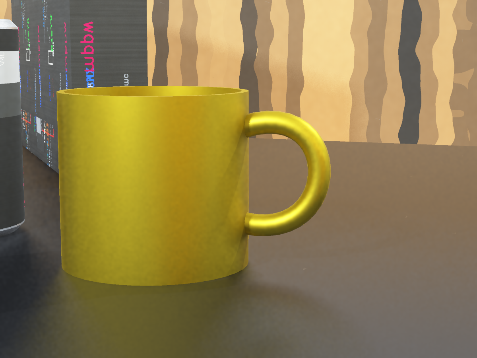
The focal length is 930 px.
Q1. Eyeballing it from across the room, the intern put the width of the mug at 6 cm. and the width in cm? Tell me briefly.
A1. I'd say 12 cm.

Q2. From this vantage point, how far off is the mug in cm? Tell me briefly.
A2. Somewhere near 38 cm.

